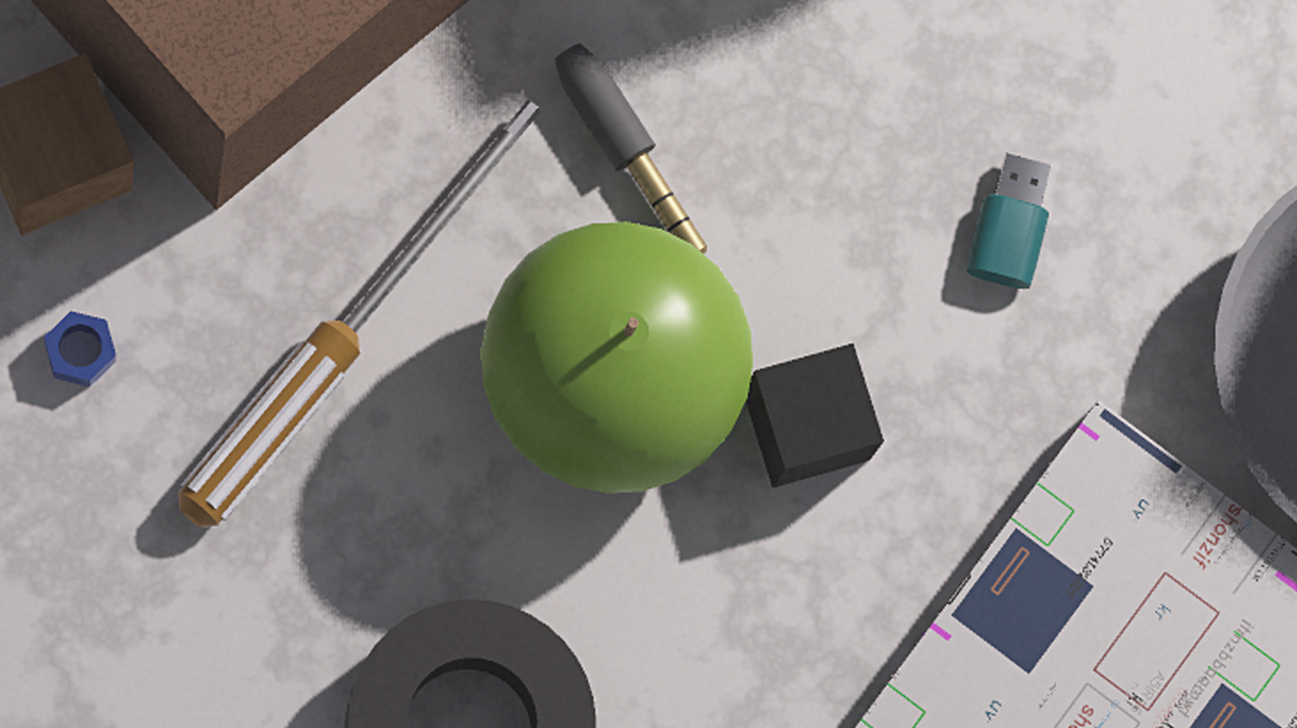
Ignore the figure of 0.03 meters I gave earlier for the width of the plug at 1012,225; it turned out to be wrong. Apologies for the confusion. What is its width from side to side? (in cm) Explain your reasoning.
Distance: about 144.2 cm
Endpoints: (980, 212), (1045, 228)
Apparent size = sqrt((1045 - 980)^2 + (228 - 212)^2) = 67 px
Focal length: about 5680 px
True size = distance * apparent size / focal length = 144.2 * 67 / 5680 = 1.7 cm
